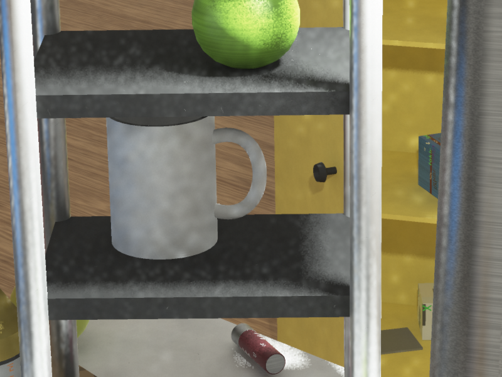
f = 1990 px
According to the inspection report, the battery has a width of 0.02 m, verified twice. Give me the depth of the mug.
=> 1.52 m
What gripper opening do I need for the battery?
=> 0.02 m
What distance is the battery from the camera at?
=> 1.75 m
